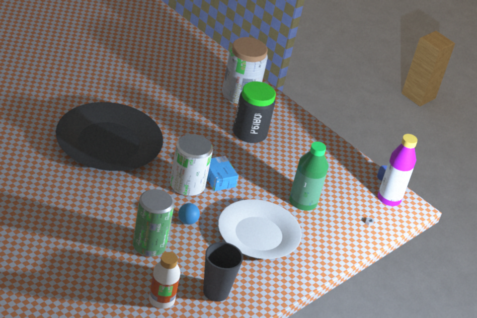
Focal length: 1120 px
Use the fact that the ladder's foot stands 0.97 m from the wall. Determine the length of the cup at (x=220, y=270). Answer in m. around 0.11 m
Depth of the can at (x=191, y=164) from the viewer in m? Maybe 2.23 m.
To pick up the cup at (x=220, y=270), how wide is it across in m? That'd be about 0.06 m.
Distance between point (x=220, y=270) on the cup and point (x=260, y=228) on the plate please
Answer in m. Around 0.25 m, point to point.
